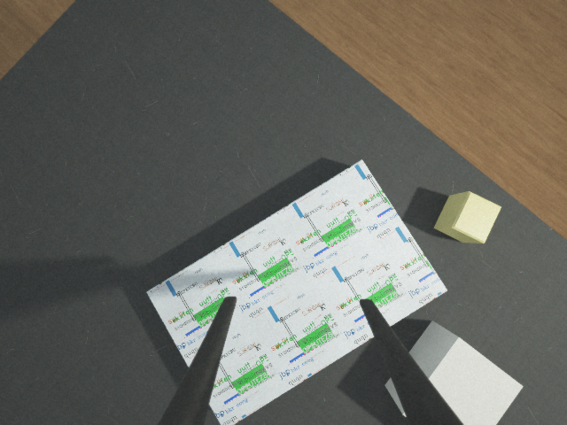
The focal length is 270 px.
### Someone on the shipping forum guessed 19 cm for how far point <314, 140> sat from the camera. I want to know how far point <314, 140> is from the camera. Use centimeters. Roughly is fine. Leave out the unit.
24

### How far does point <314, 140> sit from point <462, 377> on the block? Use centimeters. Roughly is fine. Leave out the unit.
21

